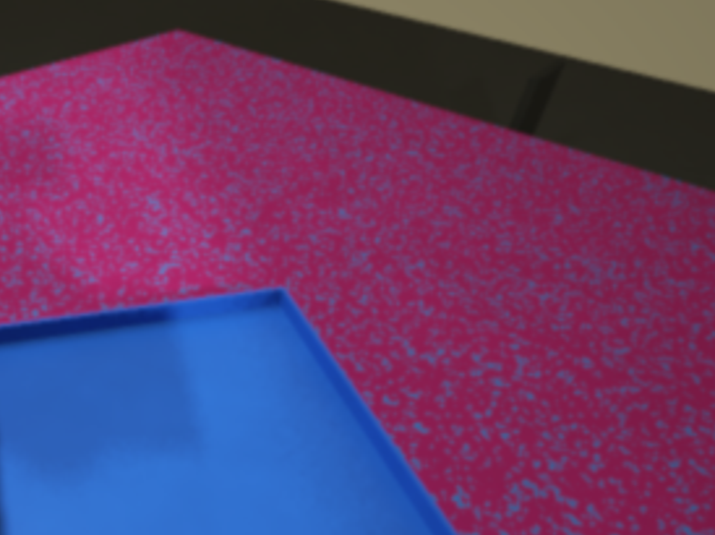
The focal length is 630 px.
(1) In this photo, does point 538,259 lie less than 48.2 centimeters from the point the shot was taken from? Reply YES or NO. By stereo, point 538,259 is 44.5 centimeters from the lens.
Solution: YES
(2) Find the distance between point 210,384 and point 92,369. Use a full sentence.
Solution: A straight line from point 210,384 to point 92,369 would be 5.5 centimeters long.
